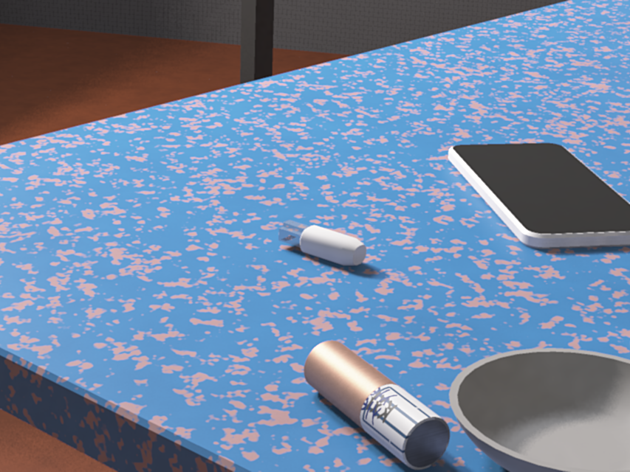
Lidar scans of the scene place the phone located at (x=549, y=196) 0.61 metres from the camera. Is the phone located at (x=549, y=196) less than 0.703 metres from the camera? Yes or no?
Yes.
